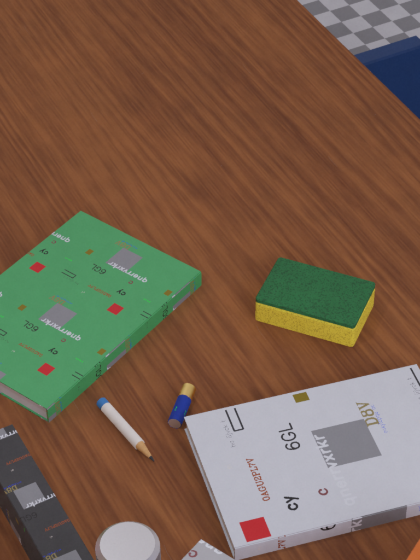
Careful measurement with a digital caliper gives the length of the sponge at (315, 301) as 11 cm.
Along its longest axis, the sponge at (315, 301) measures 11 cm.
